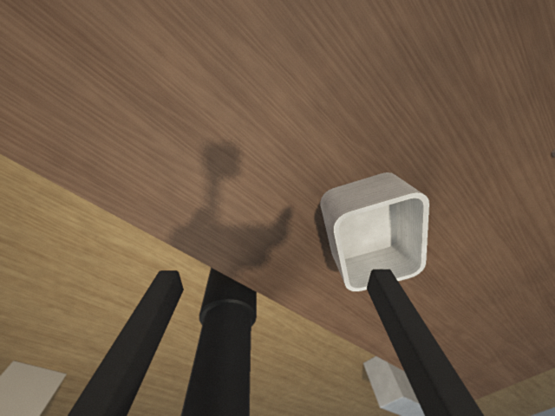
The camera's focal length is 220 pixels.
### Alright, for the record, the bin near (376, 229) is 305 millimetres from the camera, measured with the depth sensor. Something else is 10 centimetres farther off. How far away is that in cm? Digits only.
40.5

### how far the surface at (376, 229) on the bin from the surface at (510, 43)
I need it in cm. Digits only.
22.4

